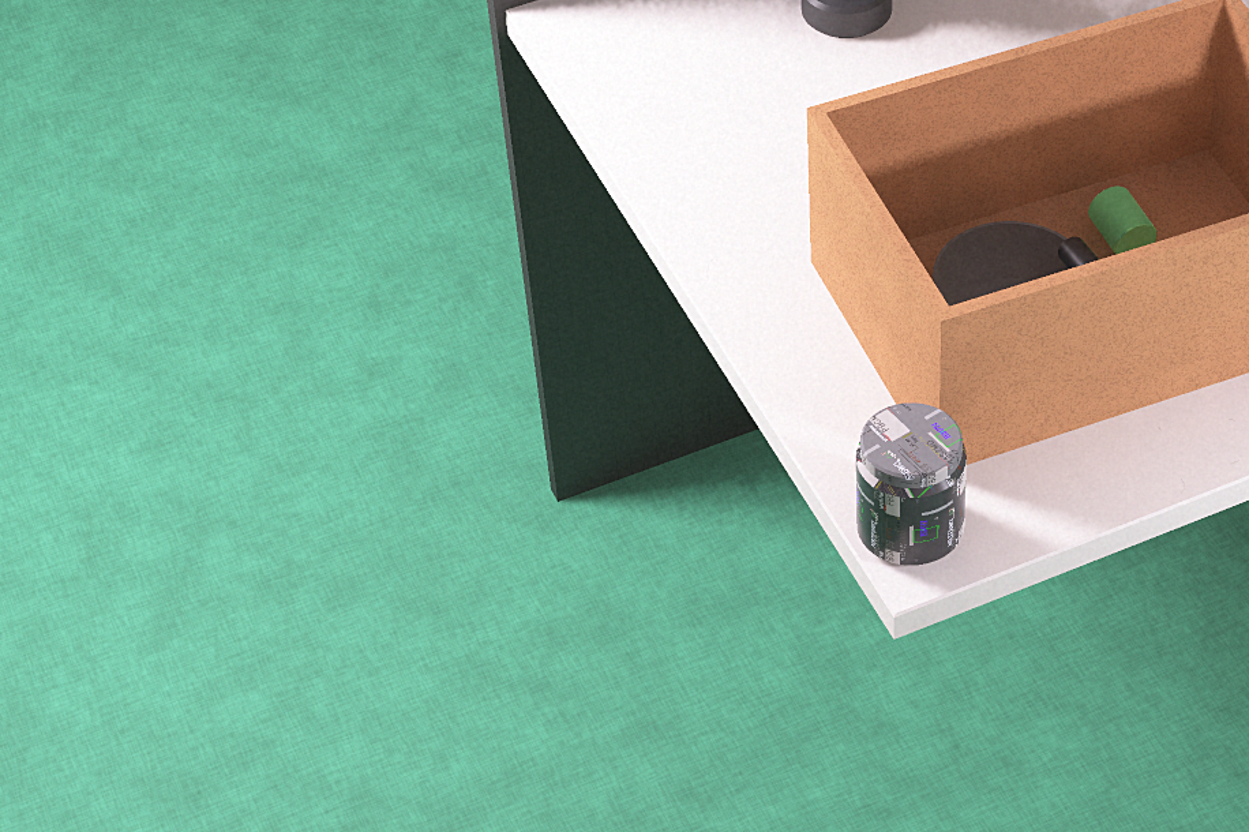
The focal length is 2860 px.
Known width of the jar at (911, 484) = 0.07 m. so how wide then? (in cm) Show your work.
True span: about 7.0 cm (as stated)
There's nothing to calculate: the width is 7.0 cm.
